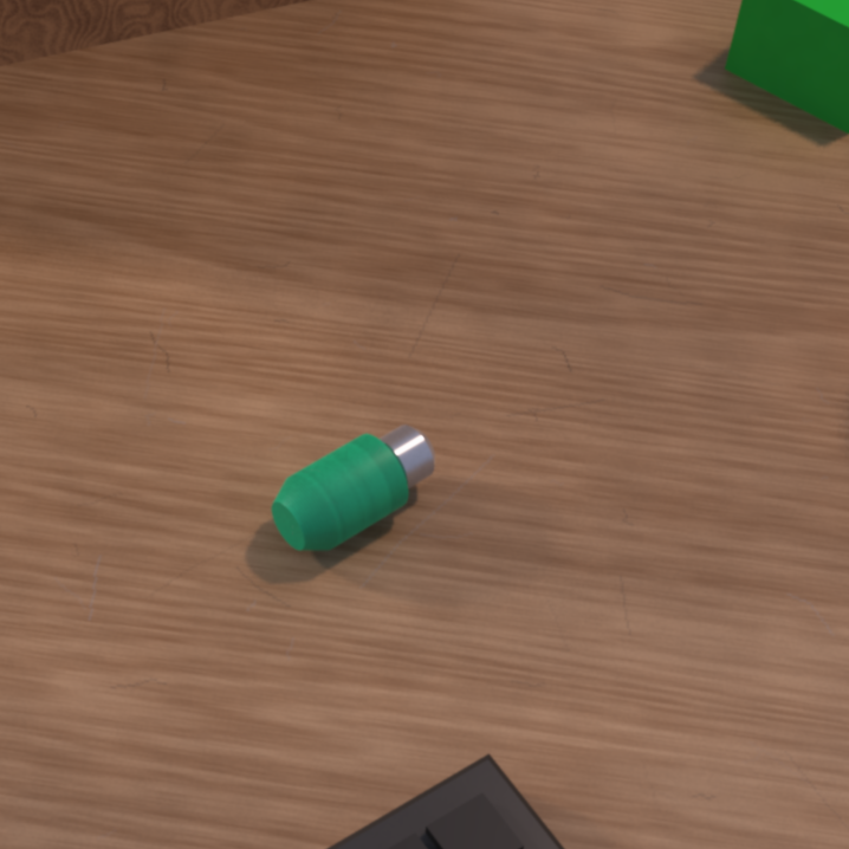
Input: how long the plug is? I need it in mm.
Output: Approximately 47 millimetres.
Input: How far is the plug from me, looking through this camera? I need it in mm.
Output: Approximately 469 millimetres.
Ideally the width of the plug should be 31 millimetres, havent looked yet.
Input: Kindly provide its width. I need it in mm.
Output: Approximately 22 millimetres.
